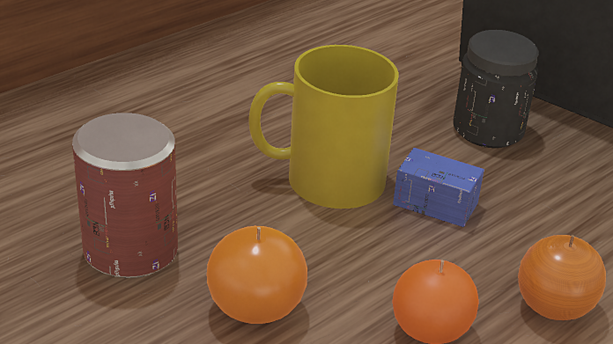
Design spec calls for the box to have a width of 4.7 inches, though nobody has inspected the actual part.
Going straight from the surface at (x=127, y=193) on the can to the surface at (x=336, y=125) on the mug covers 7.5 inches.
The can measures 2.8 inches across.
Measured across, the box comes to 2.9 inches.
